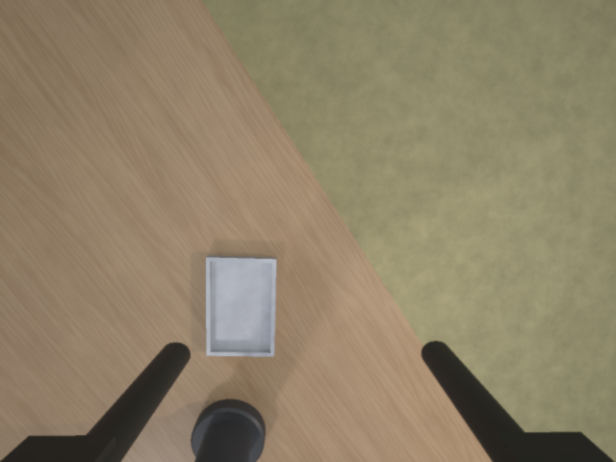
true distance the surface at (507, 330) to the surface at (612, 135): 0.715 m
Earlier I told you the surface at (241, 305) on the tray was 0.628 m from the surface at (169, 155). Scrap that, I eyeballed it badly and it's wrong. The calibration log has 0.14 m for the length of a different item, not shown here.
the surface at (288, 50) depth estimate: 1.02 m
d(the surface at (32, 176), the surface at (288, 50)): 0.835 m
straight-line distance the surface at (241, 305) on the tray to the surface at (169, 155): 0.191 m
